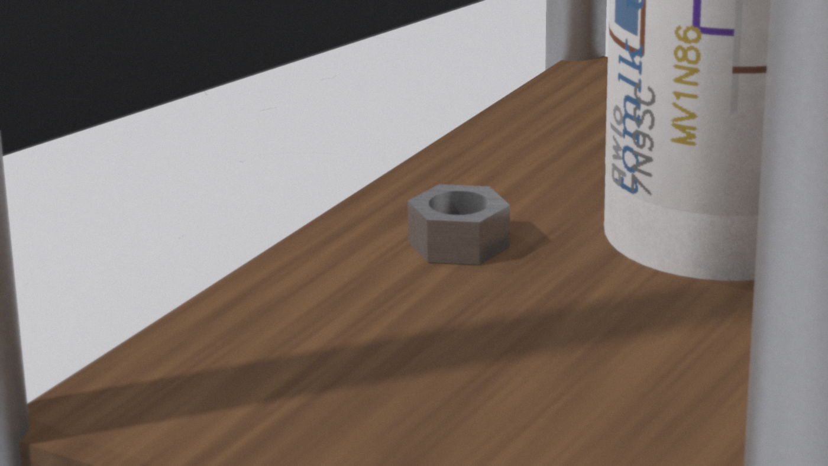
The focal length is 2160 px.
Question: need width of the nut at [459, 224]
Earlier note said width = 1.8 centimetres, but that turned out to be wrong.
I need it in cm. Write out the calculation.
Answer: Distance from the camera: about 46.5 cm
Endpoints: (408, 224), (509, 225)
Size in the image = sqrt((509 - 408)^2 + (225 - 224)^2) = 101 px
Physical size = distance from the camera * size in the image / focal length = 46.5 * 101 / 2160 = 2.2 cm
